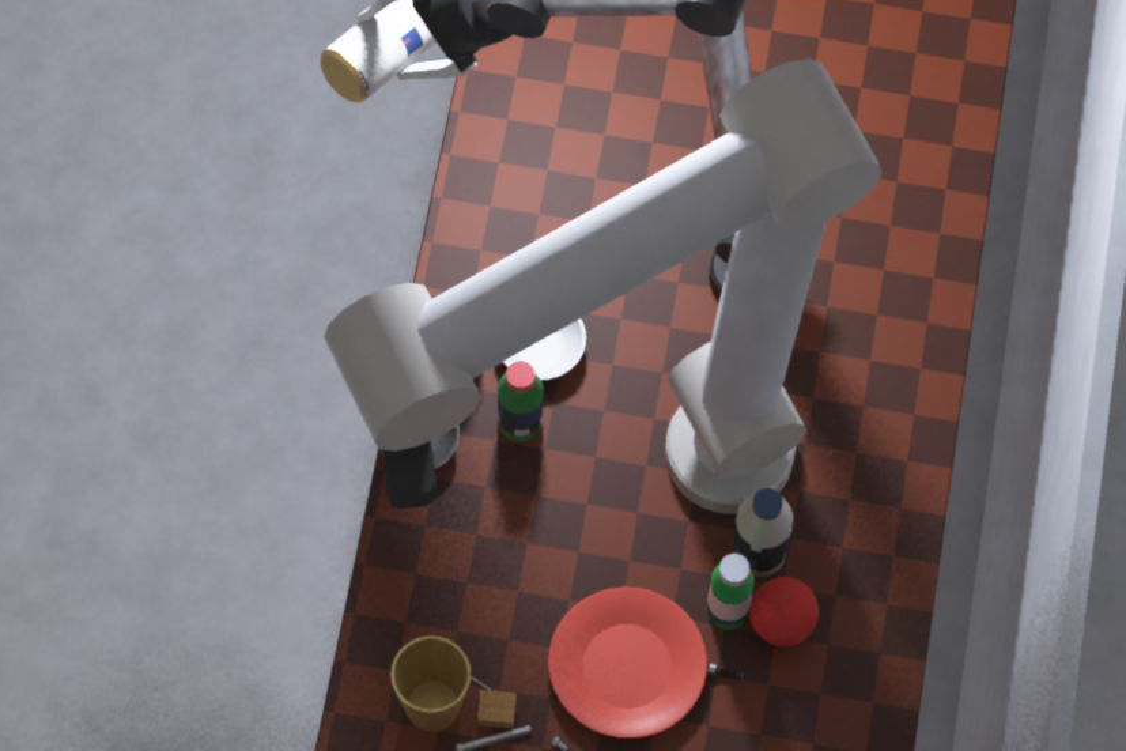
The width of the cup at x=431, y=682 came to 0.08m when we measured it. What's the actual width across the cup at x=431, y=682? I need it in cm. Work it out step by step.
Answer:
Actual size = 8.0 cm (from the question)
There's nothing to calculate: the width is 8.0 cm.
